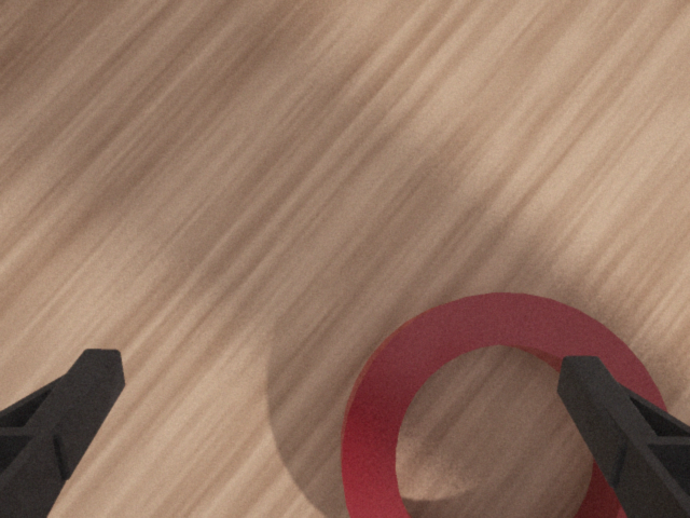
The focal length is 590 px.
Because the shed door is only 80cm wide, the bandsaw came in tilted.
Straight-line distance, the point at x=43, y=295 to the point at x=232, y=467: 9.5cm.
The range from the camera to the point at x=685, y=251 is 22.8cm.
